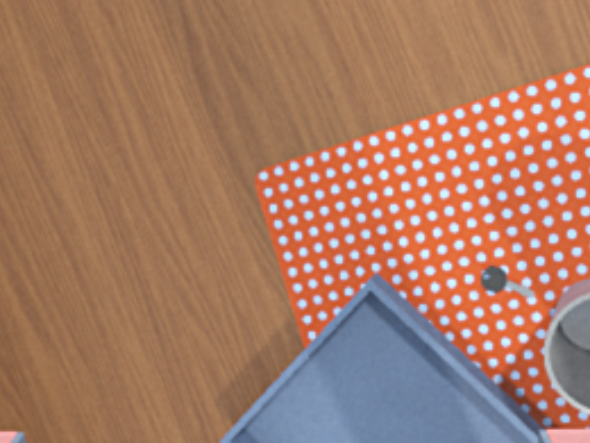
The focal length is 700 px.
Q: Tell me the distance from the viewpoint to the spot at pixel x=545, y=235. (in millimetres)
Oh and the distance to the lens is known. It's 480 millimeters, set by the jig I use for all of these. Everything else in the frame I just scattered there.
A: 480 millimeters.
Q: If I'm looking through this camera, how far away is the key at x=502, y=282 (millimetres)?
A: About 489 millimeters.
